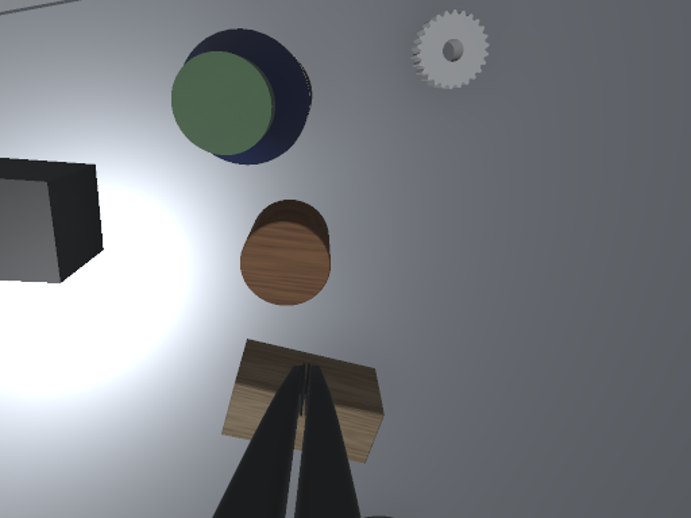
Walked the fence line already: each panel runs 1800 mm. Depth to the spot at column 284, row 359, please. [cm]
33.2
